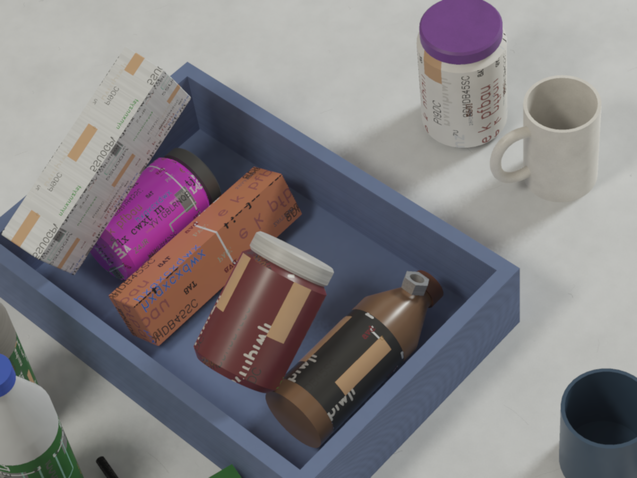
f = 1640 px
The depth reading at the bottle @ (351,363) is 4.2 feet.
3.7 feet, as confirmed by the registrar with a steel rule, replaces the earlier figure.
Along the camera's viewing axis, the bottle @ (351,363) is 3.7 feet out.
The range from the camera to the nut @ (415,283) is 3.8 feet.
